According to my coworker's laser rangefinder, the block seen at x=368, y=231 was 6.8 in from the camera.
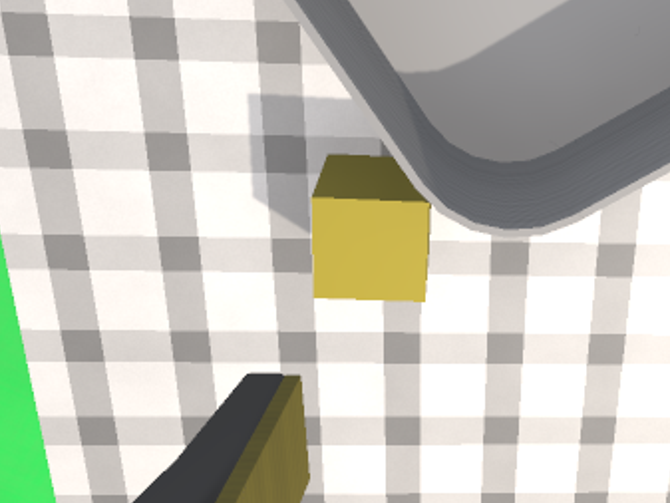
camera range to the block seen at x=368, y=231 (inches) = 6.8
